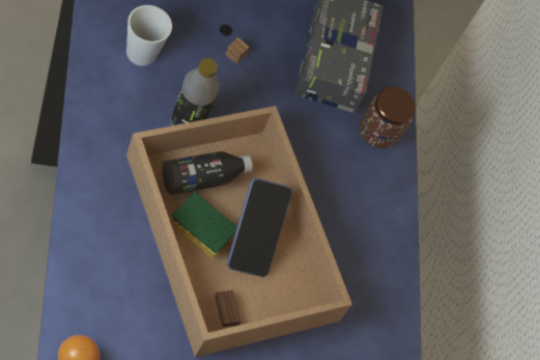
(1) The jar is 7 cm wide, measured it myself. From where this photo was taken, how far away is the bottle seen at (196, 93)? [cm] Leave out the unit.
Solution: 225
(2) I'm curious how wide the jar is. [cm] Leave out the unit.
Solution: 7
